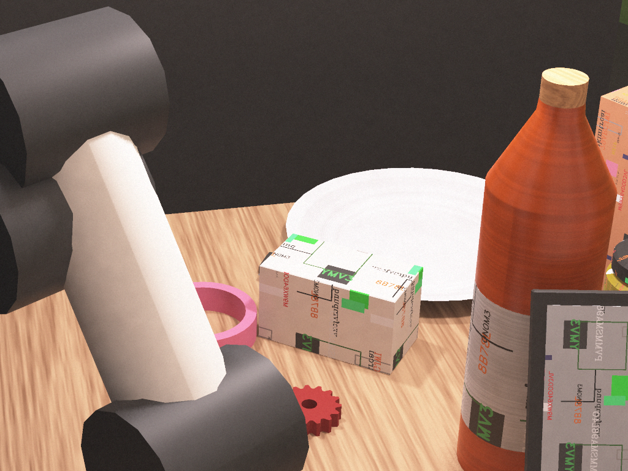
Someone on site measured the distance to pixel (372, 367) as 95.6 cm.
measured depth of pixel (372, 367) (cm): 95.6
